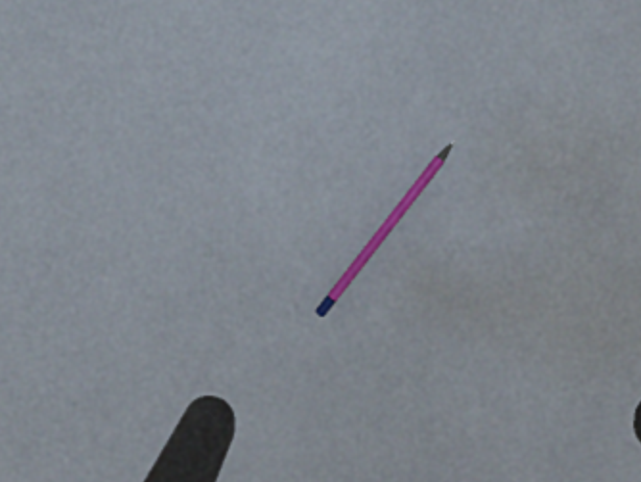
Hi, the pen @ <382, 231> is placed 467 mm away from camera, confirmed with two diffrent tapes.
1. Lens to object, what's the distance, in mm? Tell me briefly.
The depth is 467 mm.
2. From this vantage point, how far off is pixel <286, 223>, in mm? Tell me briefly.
The depth is 478 mm.
